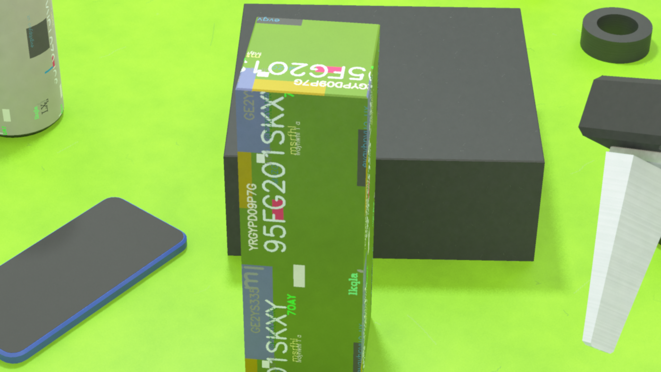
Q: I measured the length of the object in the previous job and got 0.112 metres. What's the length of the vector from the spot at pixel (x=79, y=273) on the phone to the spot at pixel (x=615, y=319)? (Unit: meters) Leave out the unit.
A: 0.363
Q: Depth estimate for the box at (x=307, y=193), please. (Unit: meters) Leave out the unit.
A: 0.79
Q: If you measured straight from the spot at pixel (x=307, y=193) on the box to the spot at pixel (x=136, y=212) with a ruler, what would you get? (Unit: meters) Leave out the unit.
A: 0.24
